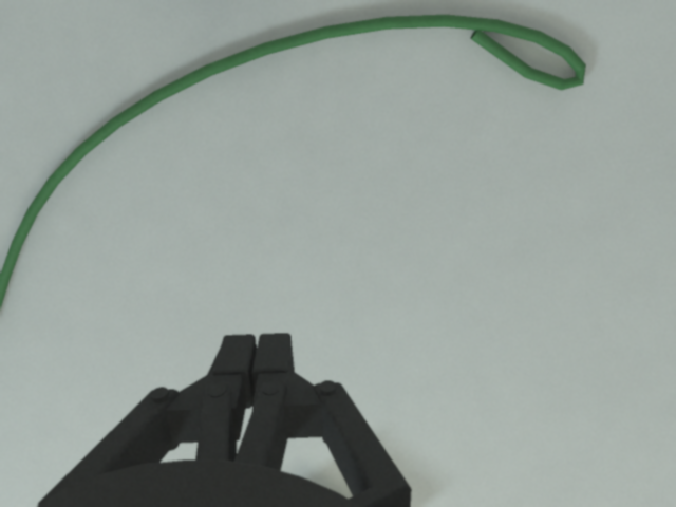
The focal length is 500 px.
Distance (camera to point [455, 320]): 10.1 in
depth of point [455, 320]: 10.1 in
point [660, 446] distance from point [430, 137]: 9.6 in
